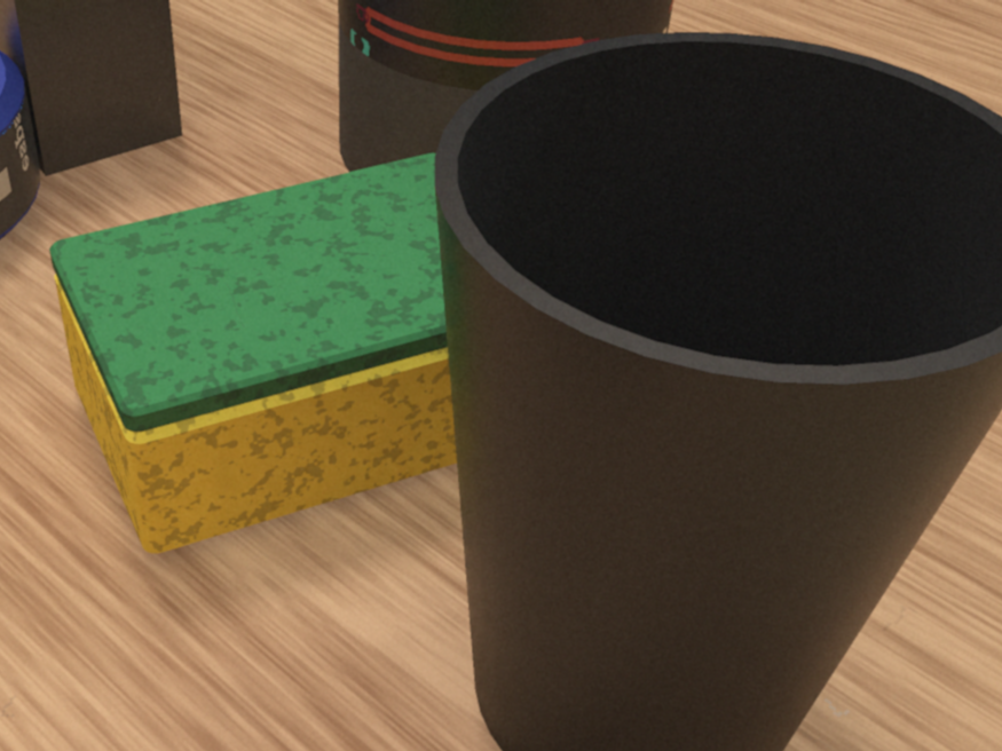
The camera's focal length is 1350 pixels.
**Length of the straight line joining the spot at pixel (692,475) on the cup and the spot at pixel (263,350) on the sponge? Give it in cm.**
11.5

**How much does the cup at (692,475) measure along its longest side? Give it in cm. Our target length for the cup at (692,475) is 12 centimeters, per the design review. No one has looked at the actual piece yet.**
11.2

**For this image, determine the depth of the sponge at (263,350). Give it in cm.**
25.8

